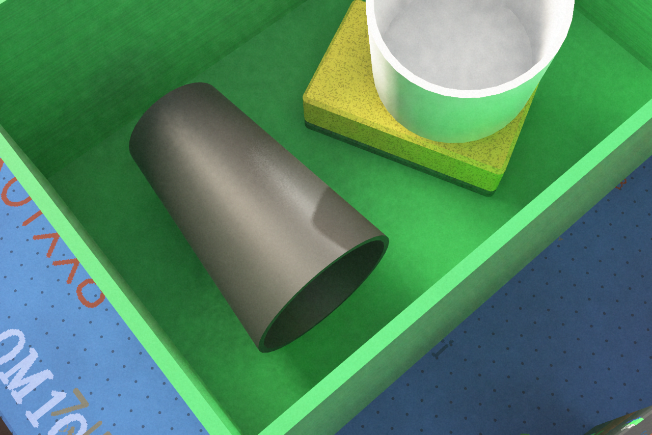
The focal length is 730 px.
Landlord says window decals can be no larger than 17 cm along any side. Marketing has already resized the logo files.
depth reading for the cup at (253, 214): 30 cm.
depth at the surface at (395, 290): 36 cm.
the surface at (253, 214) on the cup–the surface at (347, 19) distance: 14 cm.
